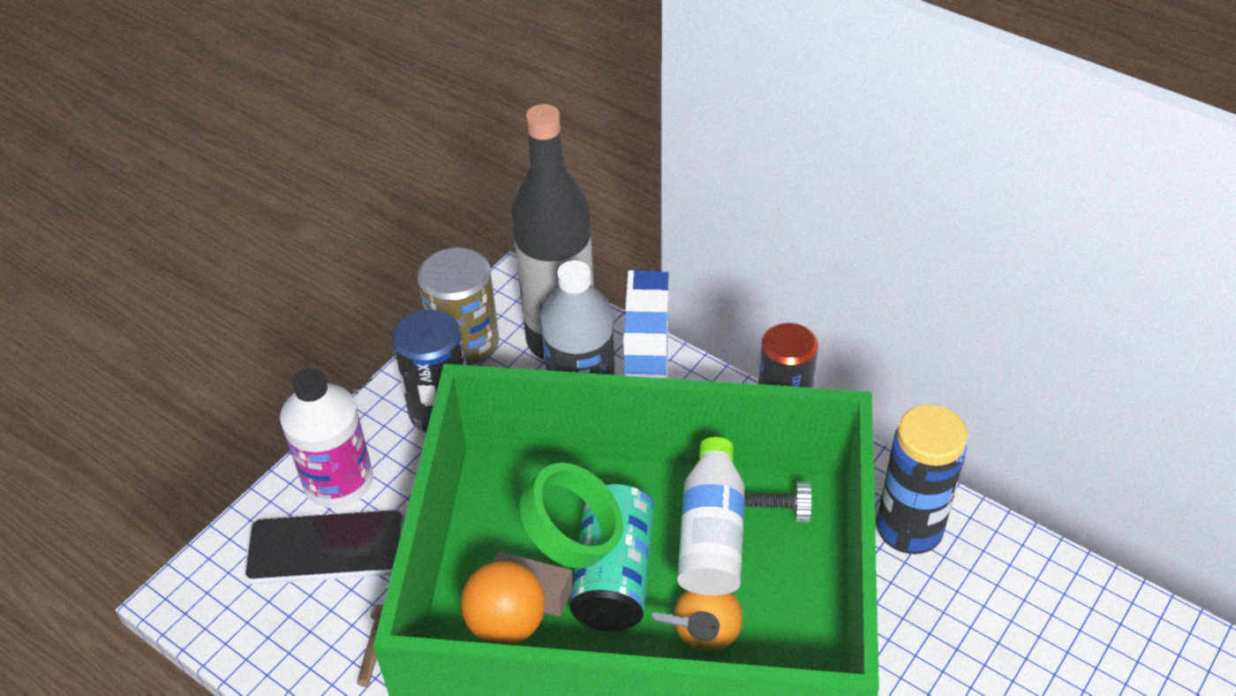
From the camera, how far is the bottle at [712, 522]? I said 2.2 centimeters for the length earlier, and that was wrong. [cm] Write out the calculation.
Actual span ≈ 14.1 cm
Edges: (708, 594), (716, 437)
Span in the image = √((716 - 708)² + (594 - 437)²) = 157 px
Focal length ≈ 1360 px
Distance = focal length · actual span / span in the image = 1360 · 14.1 / 157 = 122.1 cm
